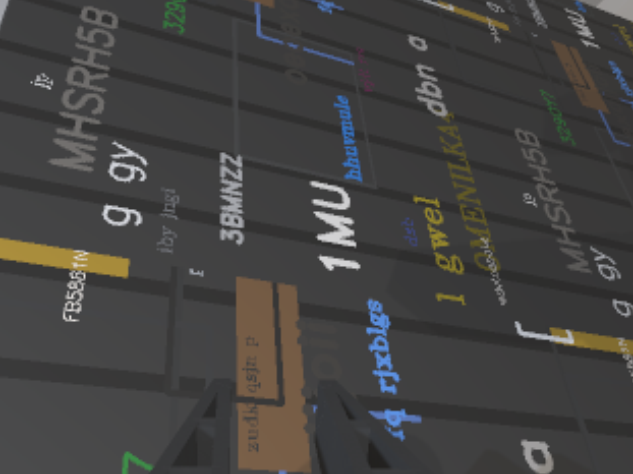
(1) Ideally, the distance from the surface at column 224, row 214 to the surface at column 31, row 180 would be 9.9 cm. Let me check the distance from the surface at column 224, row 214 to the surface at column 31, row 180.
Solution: 10.5 cm
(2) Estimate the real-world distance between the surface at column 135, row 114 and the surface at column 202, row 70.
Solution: 7 cm
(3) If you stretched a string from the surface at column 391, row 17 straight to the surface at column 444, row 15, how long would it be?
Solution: 7.3 cm
